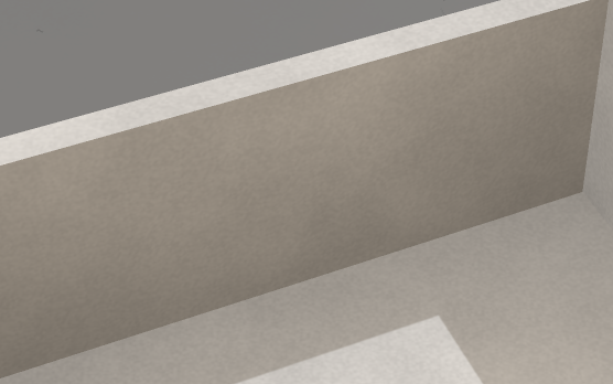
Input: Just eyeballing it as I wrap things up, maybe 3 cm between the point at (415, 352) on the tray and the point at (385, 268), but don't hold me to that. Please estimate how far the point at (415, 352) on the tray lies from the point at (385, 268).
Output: 1.9 cm.
